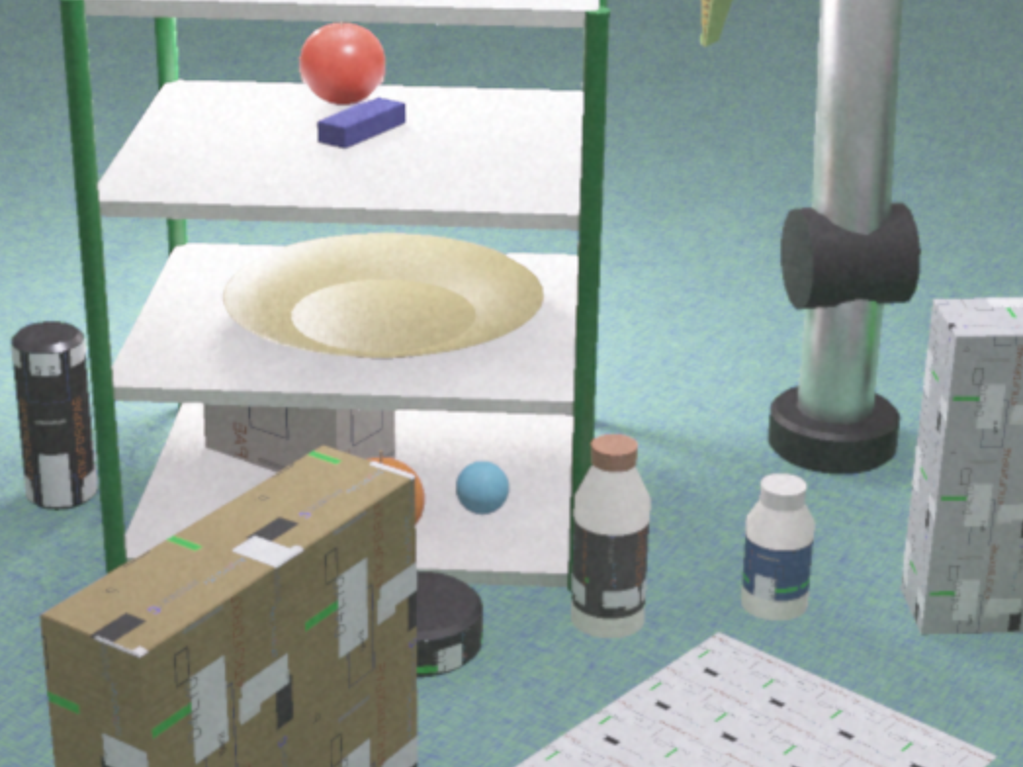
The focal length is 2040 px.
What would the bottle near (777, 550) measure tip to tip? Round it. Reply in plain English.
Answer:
It's 10 cm long.
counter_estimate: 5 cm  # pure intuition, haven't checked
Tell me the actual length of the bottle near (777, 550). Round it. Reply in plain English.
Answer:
It comes to about 10 cm.
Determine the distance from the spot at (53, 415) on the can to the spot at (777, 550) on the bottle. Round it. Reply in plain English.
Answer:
The distance is about 53 cm.
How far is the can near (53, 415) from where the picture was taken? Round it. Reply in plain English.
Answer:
The can near (53, 415) sits about 148 cm away.
